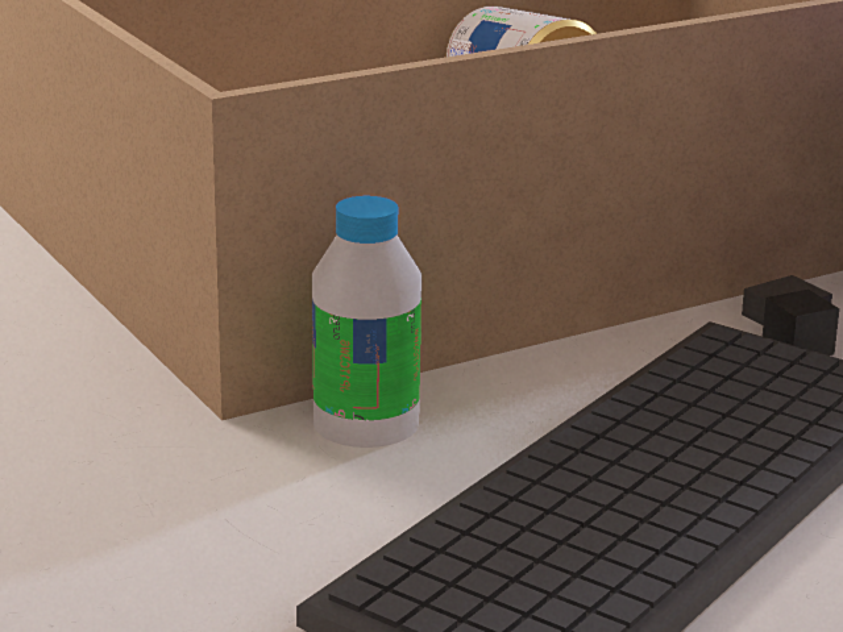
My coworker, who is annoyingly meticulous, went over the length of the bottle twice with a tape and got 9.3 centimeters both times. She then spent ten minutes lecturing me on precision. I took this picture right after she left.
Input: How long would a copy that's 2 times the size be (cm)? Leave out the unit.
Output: 18.6
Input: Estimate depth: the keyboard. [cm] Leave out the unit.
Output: 65.1
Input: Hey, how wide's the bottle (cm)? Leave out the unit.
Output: 4
